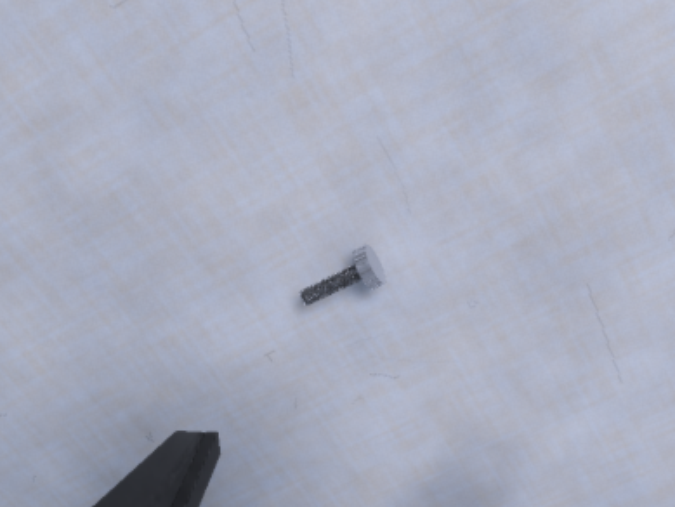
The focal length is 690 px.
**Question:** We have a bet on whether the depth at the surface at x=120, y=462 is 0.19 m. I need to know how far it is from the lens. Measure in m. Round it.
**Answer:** The distance from the camera to the surface at x=120, y=462 is 0.28 m.

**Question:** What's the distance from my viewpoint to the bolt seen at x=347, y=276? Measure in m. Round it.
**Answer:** Measured from the camera, the bolt seen at x=347, y=276 is 0.23 m away.

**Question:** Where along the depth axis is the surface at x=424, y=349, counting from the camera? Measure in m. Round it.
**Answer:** The depth of the surface at x=424, y=349 is 0.25 m.

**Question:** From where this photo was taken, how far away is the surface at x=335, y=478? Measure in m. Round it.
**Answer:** Relative to the camera, the surface at x=335, y=478 sits at a depth of 0.27 m.

